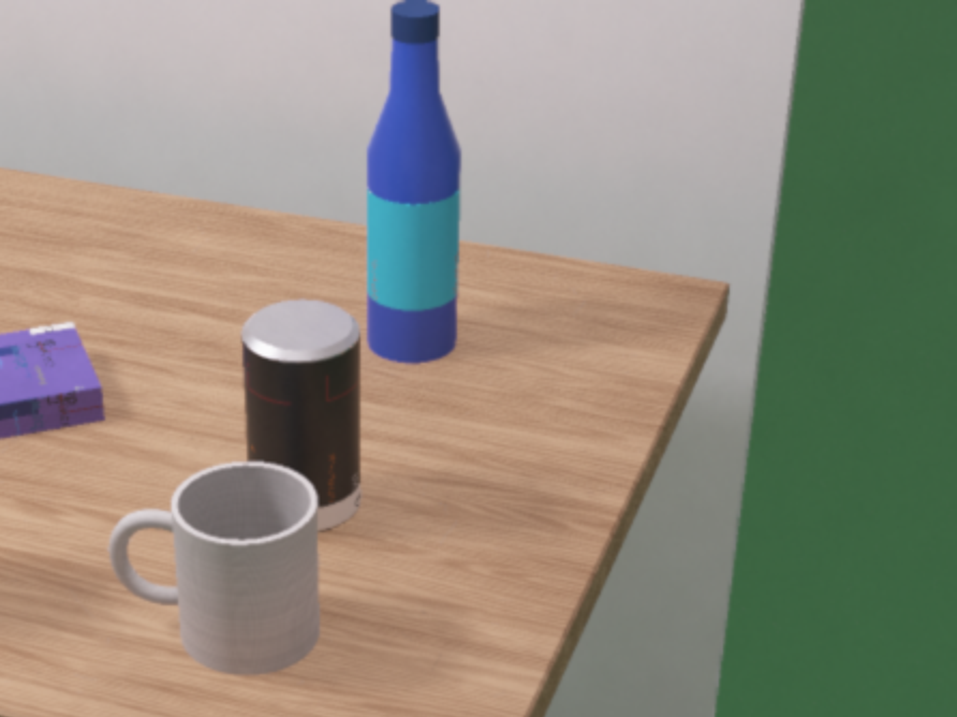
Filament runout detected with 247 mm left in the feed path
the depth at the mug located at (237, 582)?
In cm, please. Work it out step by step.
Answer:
Physical span ≈ 11.2 cm
Opposite edges: (115, 572), (316, 566)
Span in pixels = sqrt((316 - 115)^2 + (572 - 566)^2) = 201 px
Focal length ≈ 1970 px
Depth = focal length * physical span / span in pixels = 1970 * 11.2 / 201 = 109.8 cm
